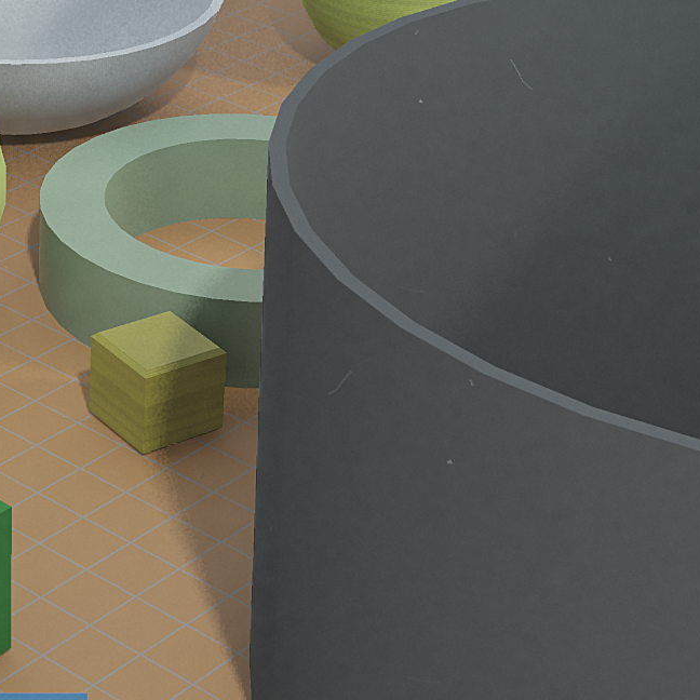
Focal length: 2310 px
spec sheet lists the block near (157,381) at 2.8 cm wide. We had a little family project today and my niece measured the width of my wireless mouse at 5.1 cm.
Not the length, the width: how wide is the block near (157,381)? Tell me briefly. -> 2.8 cm
